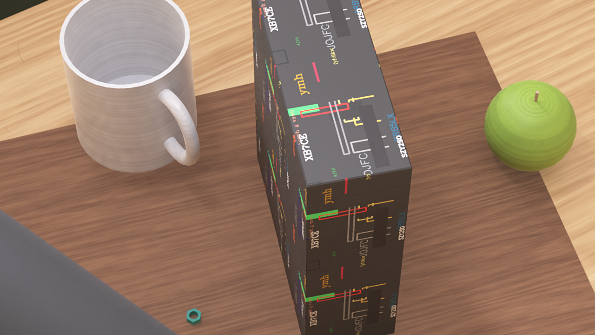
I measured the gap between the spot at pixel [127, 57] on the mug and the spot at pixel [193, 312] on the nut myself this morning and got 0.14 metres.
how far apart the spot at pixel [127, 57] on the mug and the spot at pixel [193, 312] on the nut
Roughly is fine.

0.14 metres

